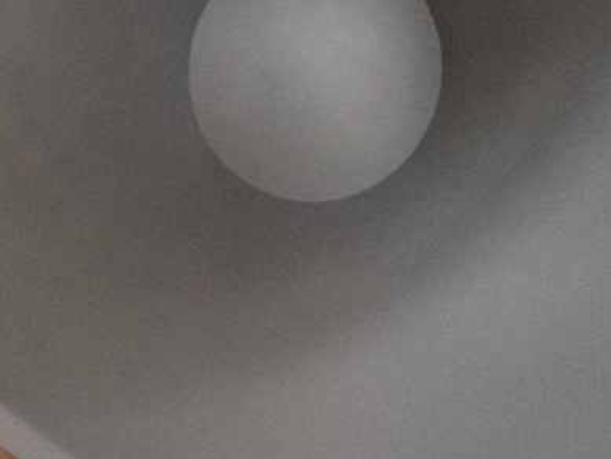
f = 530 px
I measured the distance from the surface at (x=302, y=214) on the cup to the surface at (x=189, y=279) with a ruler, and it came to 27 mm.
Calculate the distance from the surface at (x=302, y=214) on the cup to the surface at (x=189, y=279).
27 mm.

